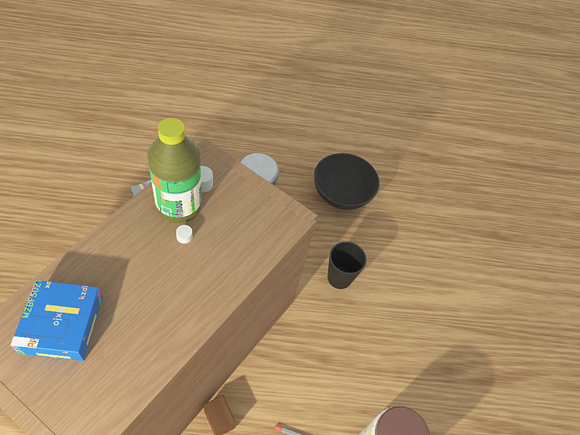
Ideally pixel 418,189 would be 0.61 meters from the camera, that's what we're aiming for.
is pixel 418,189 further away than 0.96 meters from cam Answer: Yes.
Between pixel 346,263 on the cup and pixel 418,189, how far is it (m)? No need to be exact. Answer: Around 0.27 meters.
